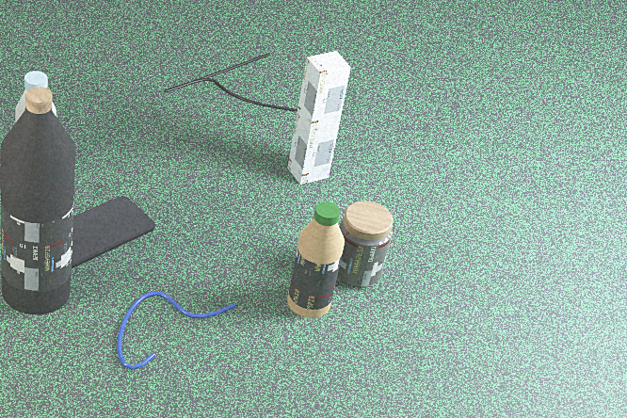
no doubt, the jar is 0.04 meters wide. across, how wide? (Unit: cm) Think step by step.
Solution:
True size = 4.0 cm (given)
So the width is 4.0 cm.
